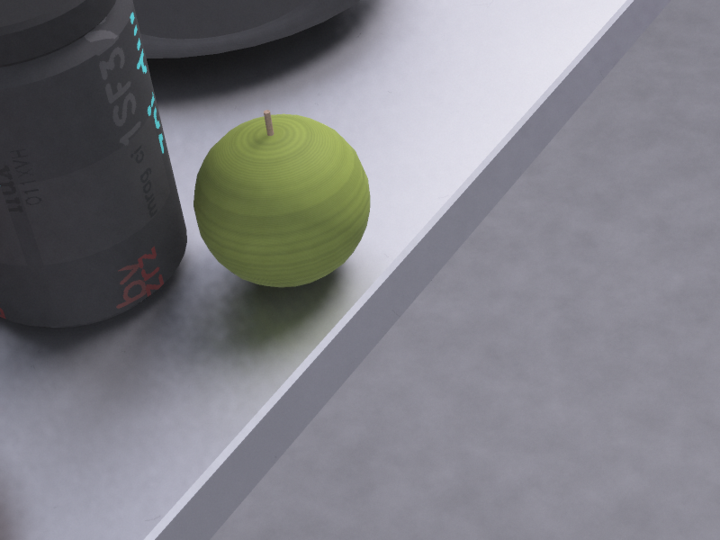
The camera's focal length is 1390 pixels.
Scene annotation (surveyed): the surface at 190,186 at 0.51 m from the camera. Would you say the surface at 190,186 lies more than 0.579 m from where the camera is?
No

